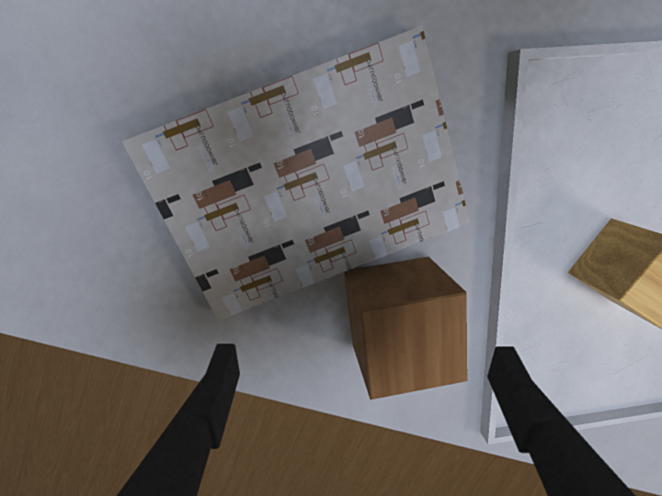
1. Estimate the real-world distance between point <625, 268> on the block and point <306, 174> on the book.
About 8.3 in, straight-line.
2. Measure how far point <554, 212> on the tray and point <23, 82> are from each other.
Estimated: 13 in.
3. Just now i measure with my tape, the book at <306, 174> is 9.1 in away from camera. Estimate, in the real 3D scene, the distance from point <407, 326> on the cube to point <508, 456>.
I get 8.6 in.
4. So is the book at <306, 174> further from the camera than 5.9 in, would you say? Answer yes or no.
Yes.
